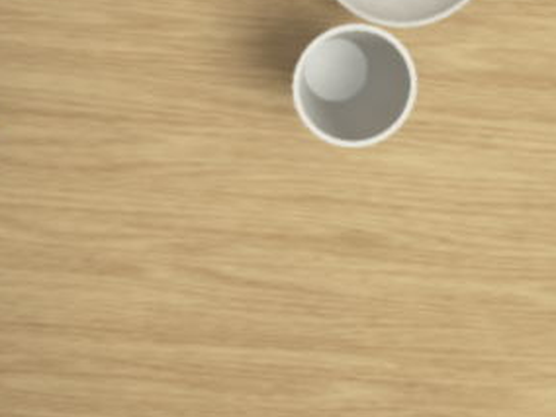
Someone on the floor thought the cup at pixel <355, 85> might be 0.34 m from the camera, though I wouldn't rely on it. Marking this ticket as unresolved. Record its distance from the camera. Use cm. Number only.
43.3

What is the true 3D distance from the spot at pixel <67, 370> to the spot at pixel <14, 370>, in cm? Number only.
3.9

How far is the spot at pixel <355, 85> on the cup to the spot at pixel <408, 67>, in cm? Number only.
8

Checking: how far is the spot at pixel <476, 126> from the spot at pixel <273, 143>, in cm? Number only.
14.3

